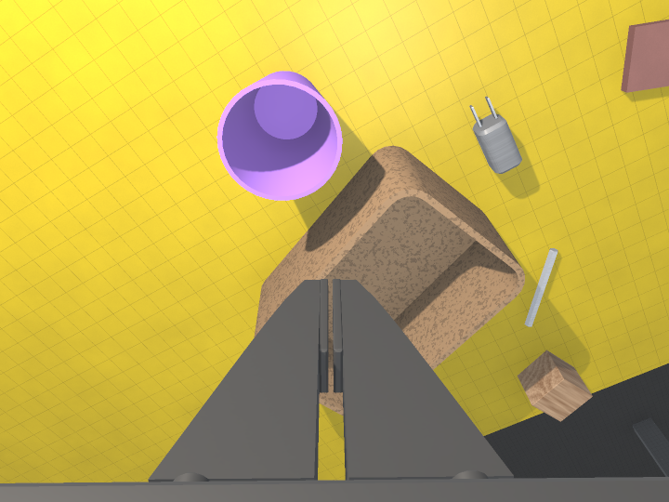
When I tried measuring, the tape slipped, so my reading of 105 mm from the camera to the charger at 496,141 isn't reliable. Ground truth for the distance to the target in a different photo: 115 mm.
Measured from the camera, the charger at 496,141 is 385 mm away.
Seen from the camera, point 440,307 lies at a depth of 442 mm.
